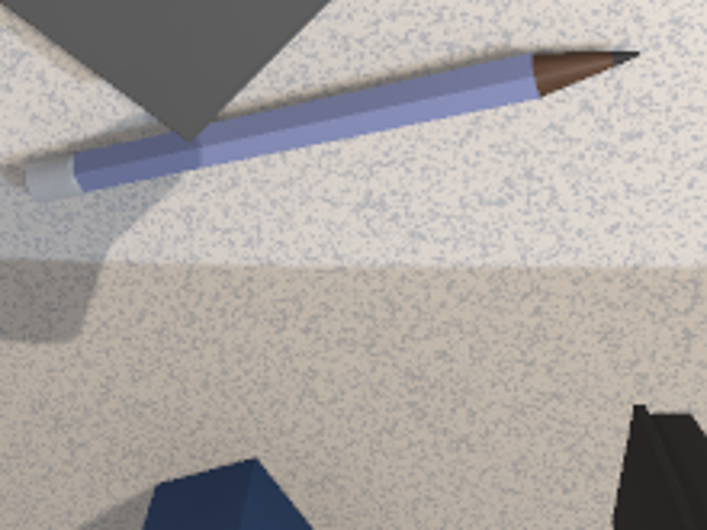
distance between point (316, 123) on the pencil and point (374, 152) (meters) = 0.018
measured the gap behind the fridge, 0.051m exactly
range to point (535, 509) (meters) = 0.305
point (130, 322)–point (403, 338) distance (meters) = 0.061
